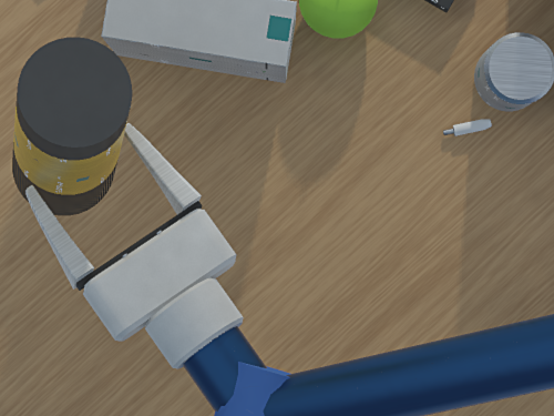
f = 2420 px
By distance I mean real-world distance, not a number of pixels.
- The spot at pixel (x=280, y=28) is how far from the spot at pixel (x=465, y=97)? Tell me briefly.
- It comes to 0.28 meters.
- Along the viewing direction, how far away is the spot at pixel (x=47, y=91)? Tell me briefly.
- Its depth is about 1.85 meters.
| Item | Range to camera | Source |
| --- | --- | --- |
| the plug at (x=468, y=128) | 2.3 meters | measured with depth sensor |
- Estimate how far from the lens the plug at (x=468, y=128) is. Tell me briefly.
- You said it's 2.3 meters.
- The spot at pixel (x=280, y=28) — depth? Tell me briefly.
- Depth: 2.11 meters.
